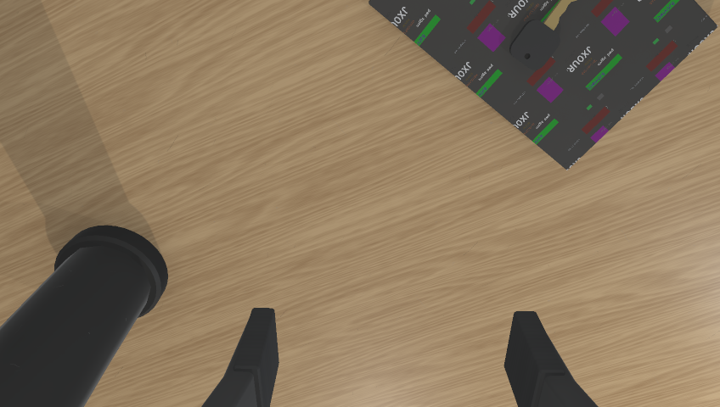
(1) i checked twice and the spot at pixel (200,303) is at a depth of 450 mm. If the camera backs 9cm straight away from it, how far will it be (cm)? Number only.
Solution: 54
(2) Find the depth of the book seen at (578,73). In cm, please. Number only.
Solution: 34
